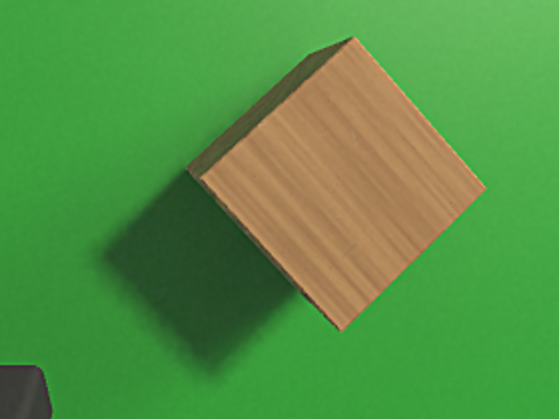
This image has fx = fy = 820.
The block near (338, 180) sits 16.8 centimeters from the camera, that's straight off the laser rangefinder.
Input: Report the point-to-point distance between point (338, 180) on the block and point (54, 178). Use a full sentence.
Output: Measured in 3D, the distance from point (338, 180) on the block to point (54, 178) is 7.4 centimeters.
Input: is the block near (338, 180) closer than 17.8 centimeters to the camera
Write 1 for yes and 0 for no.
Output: 1
